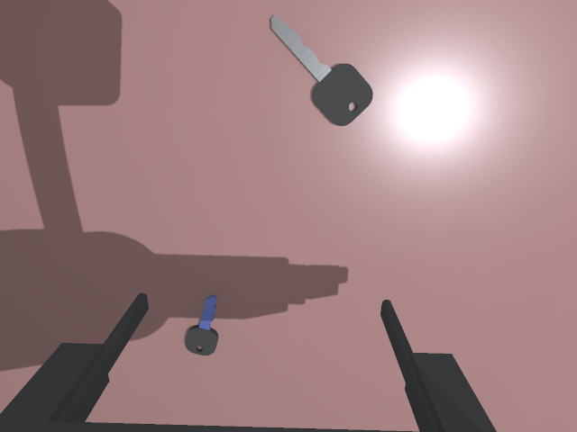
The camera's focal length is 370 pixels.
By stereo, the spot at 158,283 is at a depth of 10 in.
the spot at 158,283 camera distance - 10 in
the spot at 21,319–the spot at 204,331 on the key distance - 5.2 in
